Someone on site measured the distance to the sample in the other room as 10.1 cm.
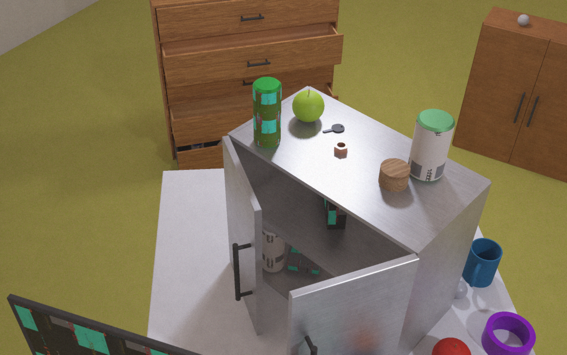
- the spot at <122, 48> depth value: 379.8 cm
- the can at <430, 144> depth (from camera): 106.4 cm
